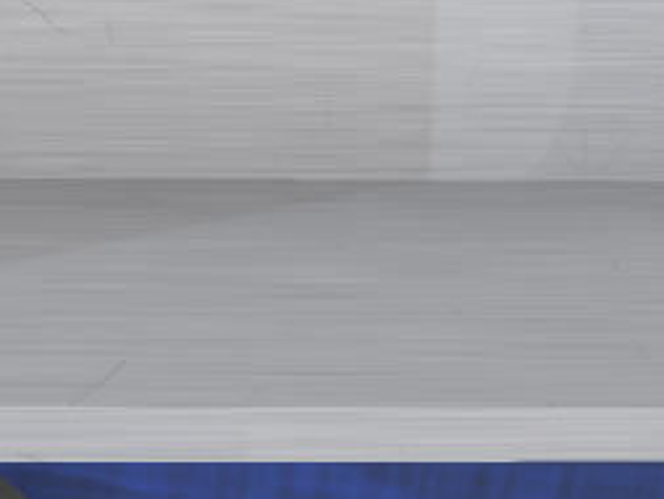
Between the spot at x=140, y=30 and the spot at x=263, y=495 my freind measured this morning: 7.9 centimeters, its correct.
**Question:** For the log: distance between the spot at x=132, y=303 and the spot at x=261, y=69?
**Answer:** 4.6 centimeters.

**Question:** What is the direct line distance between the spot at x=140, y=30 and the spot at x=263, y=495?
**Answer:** 7.9 centimeters.

